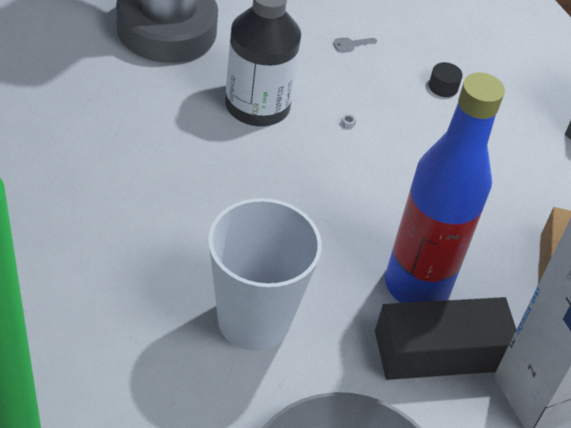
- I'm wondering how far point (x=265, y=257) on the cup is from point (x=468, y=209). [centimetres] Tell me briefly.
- Approximately 17.2 cm.
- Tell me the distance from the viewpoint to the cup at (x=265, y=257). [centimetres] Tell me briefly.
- The depth is 84.8 cm.
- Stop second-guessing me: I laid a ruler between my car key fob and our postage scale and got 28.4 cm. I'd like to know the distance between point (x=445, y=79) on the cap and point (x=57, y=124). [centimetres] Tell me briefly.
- It comes to 38.3 cm.
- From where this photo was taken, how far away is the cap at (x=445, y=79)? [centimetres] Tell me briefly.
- Around 105.1 cm.
